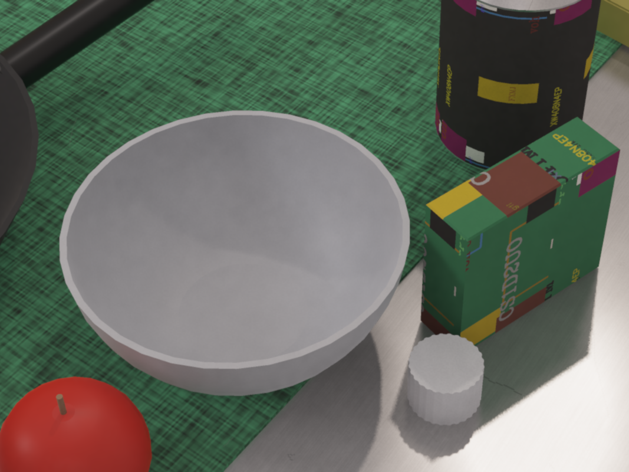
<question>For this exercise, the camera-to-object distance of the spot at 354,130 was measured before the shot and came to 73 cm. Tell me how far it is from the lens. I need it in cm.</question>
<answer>73cm</answer>
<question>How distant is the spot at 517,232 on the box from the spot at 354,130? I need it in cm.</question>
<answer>15.8cm</answer>
